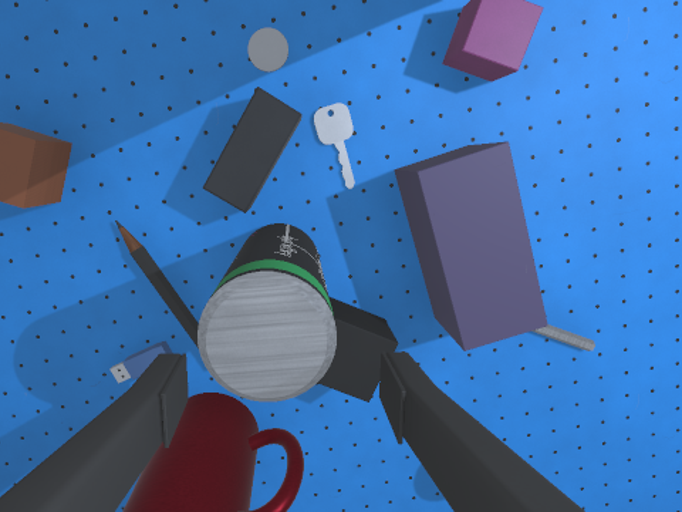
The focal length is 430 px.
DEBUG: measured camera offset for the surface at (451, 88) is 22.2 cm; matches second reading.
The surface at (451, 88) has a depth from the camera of 22.2 cm.
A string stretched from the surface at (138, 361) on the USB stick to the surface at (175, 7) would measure 18.4 cm.
